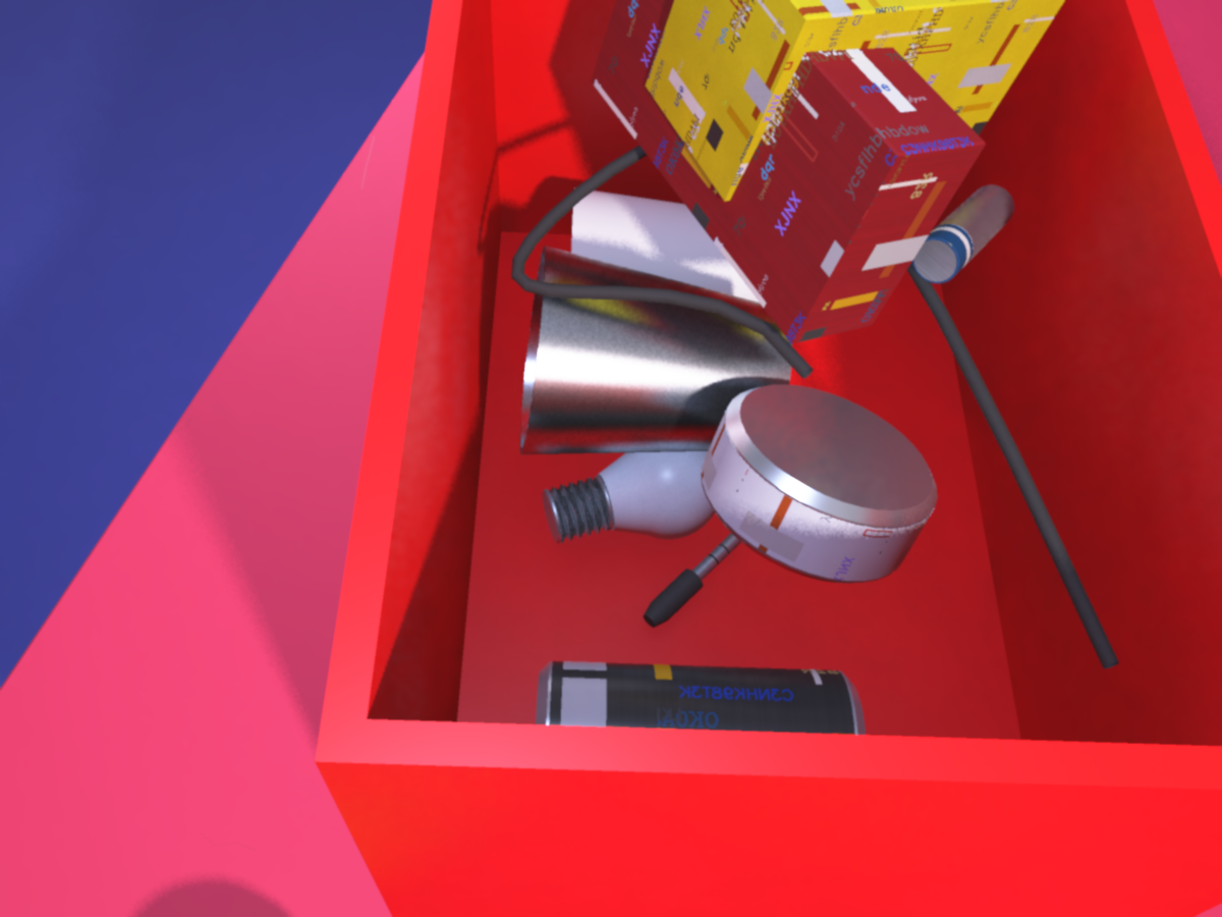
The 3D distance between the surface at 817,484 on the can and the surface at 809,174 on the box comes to 10.6 cm.
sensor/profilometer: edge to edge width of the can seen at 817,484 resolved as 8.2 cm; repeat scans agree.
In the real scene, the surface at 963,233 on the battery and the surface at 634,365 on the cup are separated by 13.6 cm, point to point.
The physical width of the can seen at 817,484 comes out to 8.2 cm.
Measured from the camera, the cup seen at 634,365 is 47.4 cm away.
